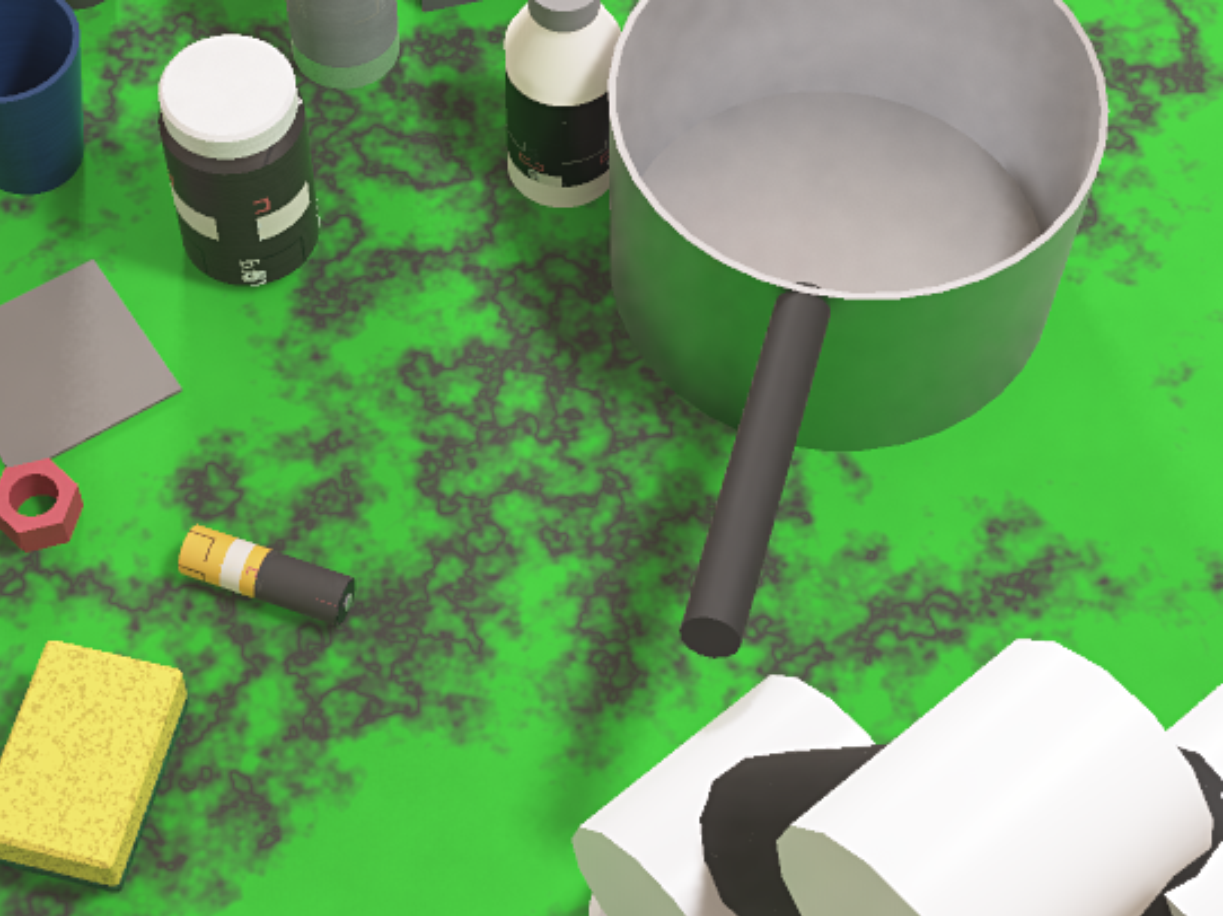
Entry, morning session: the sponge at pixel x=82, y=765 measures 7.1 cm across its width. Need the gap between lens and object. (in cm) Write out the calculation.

Actual span = 7.1 cm (from the question)
Edges: (10, 739), (154, 791)
Span in pixels = √((154 - 10)² + (791 - 739)²) = 153 px
Focal length ≈ 2600 px
Depth = focal length × actual span / span in pixels = 2600 × 7.1 / 153 = 120.7 cm
